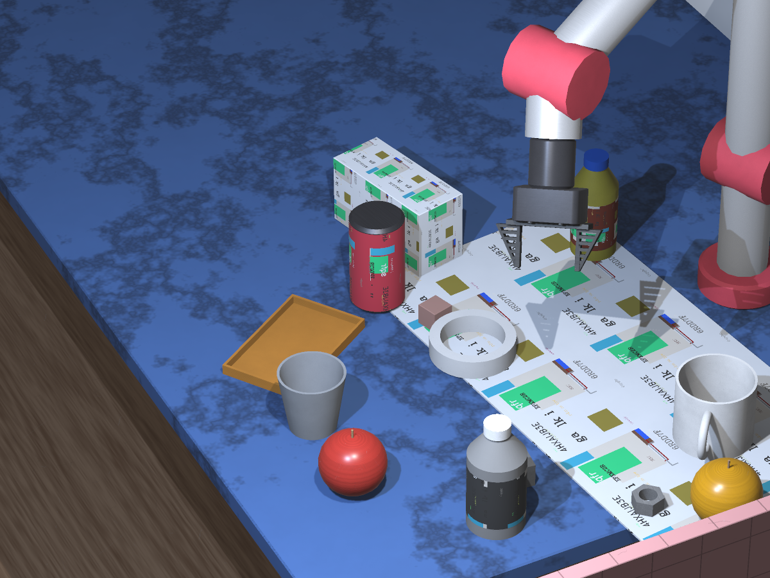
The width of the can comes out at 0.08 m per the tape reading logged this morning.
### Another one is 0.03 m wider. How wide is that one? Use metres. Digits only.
0.11

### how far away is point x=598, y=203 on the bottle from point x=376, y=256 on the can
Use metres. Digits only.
0.35

